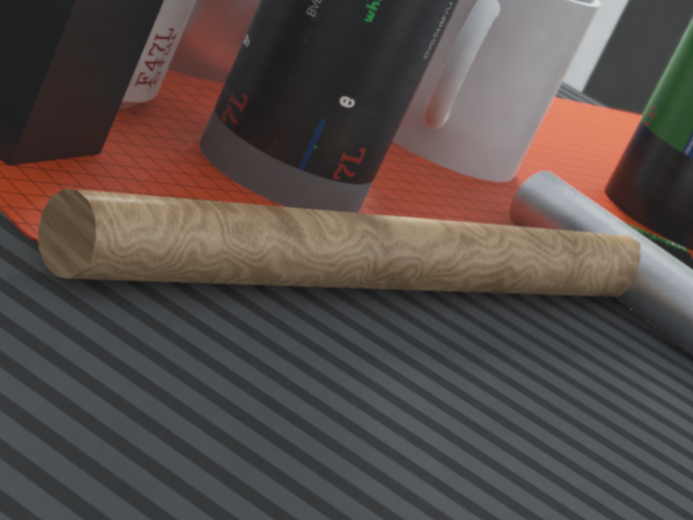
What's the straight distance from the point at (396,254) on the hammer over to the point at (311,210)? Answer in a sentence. It comes to 36 millimeters.
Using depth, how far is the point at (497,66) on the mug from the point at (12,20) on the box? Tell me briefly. About 274 millimeters apart.
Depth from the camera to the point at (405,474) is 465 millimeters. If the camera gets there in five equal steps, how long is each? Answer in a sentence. That comes to 93 millimeters.
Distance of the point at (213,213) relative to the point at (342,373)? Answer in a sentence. I get 60 millimeters.
